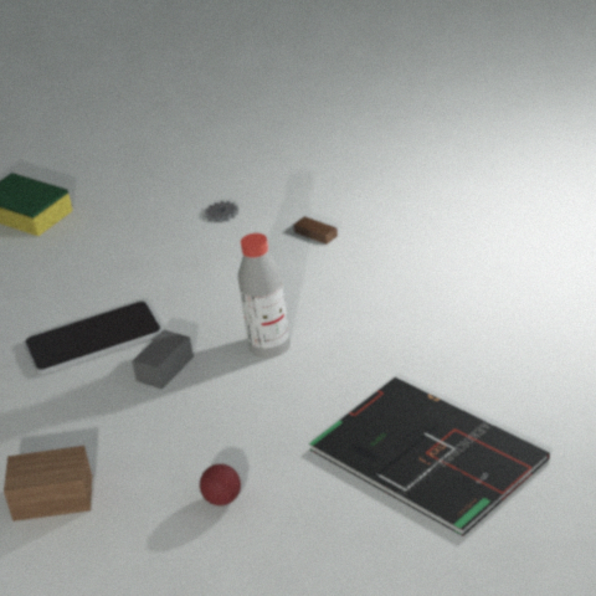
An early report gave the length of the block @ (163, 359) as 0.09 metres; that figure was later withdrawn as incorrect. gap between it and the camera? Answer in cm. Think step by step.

Actual size: about 7.4 cm
Edges: (140, 381), (185, 336)
Size in the image = sqrt((185 - 140)^2 + (381 - 336)^2) = 64 px
Focal length: about 1420 px
Distance = focal length * actual size / size in the image = 1420 * 7.4 / 64 = 164.2 cm
